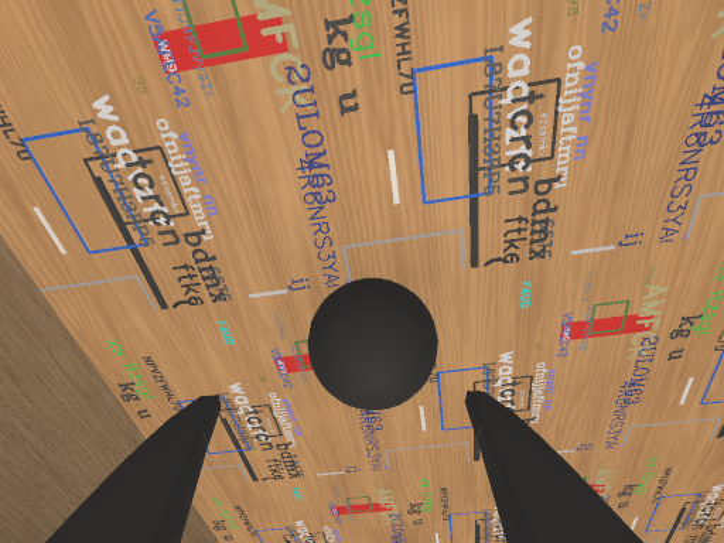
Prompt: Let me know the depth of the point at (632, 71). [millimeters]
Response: 156 millimeters

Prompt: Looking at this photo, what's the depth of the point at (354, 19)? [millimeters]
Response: 147 millimeters

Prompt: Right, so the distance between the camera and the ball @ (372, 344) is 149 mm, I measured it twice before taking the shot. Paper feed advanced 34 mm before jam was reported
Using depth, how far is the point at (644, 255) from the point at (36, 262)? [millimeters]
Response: 290 millimeters

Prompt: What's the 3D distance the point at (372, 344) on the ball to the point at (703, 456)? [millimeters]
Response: 278 millimeters

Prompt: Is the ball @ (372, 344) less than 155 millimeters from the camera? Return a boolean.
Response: true

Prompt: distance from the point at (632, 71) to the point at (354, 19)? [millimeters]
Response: 104 millimeters

